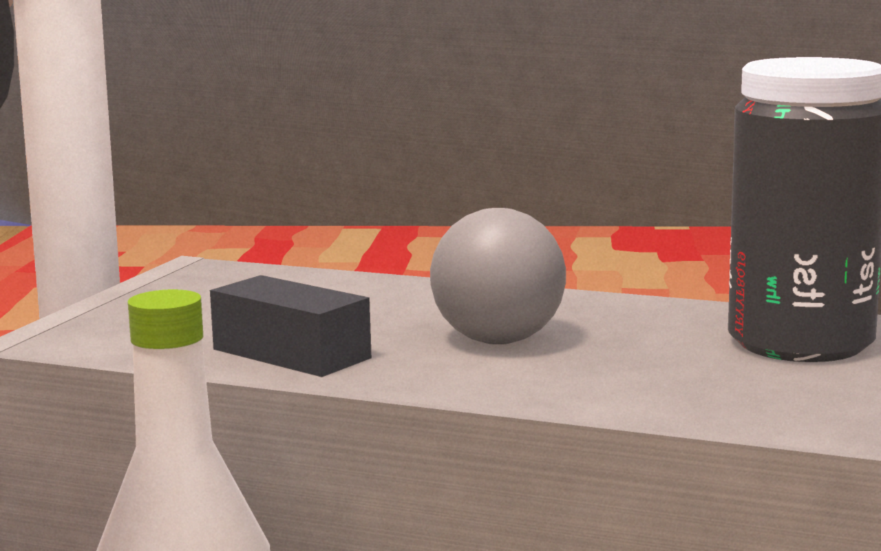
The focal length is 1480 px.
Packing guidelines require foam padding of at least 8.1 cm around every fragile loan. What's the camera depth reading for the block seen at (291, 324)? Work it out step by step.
Physical span ≈ 8.2 cm
Endpoints: (211, 309), (370, 342)
Apparent span = √((370 − 211)² + (342 − 309)²) = 162 px
Distance = focal length × physical span / apparent span = 1480 × 8.2 / 162 = 74.9 cm
